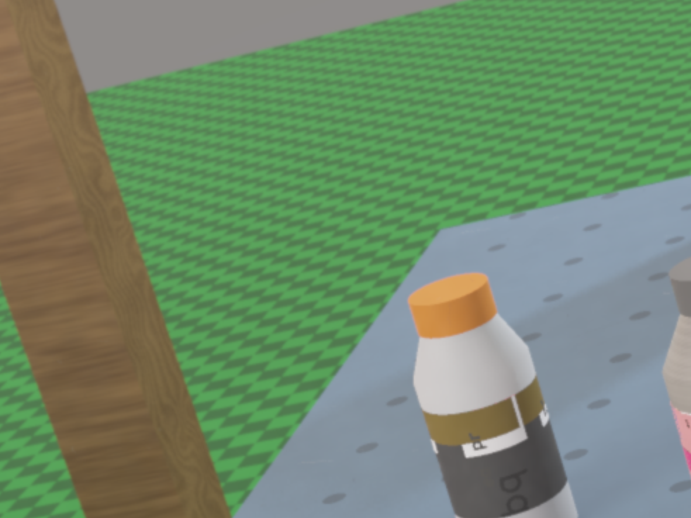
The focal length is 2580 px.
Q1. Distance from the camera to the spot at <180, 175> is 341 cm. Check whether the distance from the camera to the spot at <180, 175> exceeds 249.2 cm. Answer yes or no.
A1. Yes.

